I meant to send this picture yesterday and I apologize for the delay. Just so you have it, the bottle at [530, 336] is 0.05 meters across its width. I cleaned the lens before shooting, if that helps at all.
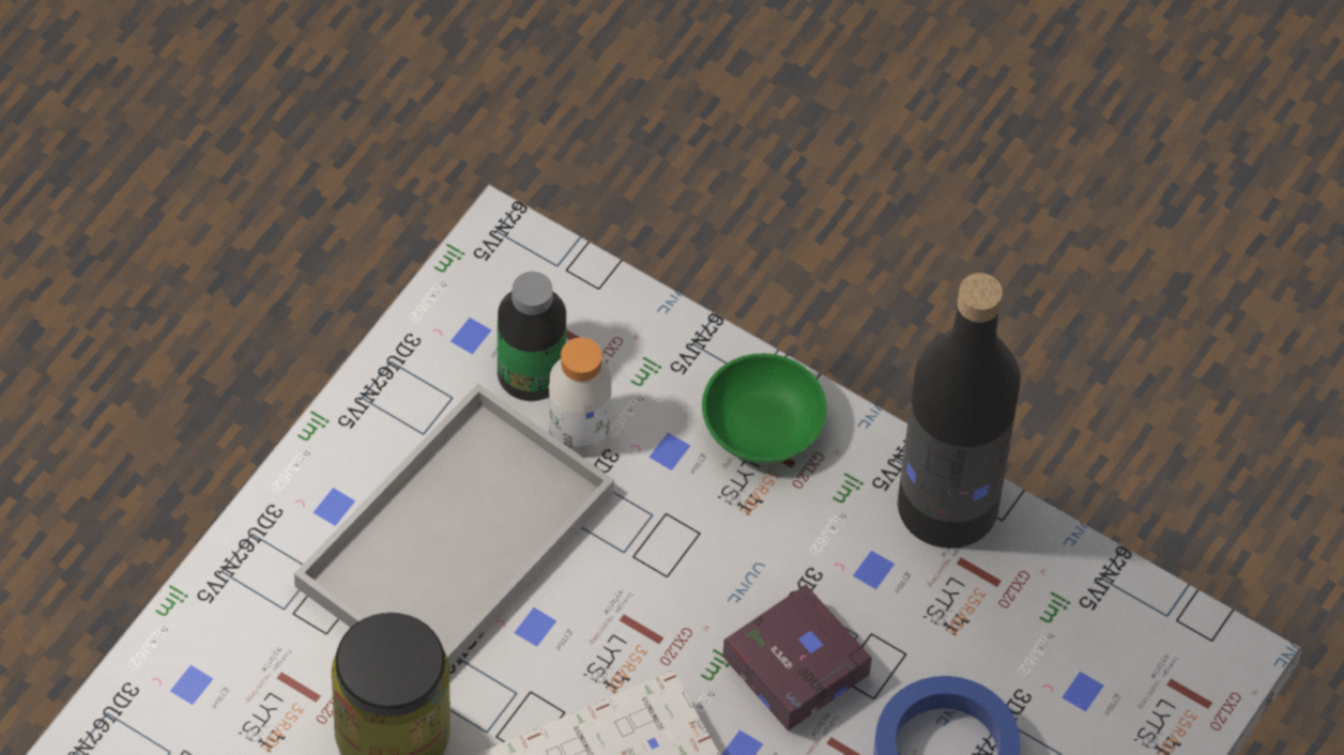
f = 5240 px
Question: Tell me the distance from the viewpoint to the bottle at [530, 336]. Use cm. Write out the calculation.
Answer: True size = 5.0 cm, as given
Edges: (498, 336), (565, 336)
Size in pixels = 565 - 498 = 67 px
Depth = focal length × true size / size in pixels = 5240 × 5.0 / 67 = 391.0 cm
